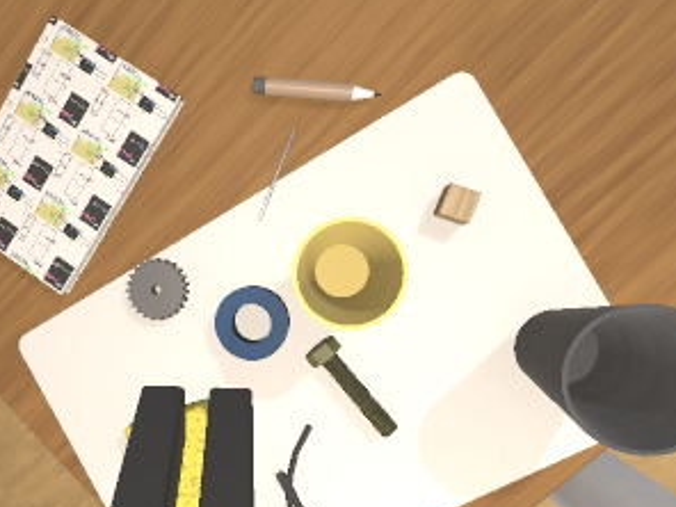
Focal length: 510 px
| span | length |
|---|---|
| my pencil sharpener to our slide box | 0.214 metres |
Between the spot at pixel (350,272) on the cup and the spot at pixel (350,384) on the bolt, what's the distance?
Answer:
0.089 metres
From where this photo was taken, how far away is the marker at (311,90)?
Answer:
0.412 metres
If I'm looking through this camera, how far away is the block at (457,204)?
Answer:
0.404 metres
